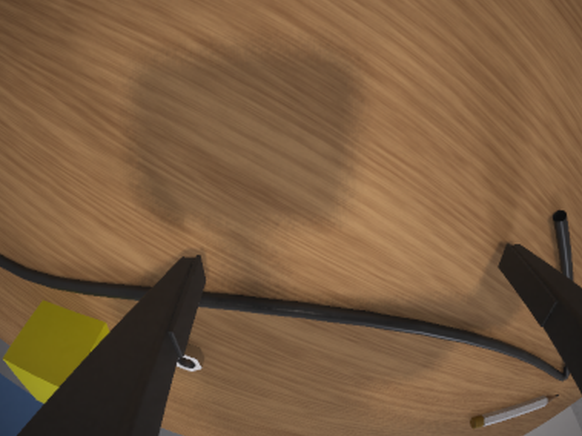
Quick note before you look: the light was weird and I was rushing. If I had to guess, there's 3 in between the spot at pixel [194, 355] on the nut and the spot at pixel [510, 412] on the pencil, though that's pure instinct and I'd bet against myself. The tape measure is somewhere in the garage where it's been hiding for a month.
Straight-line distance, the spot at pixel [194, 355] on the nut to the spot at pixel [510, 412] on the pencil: 9 in.
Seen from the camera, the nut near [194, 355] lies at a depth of 5 in.
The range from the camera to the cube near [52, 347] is 4 in.
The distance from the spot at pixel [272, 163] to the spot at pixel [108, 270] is 3 in.
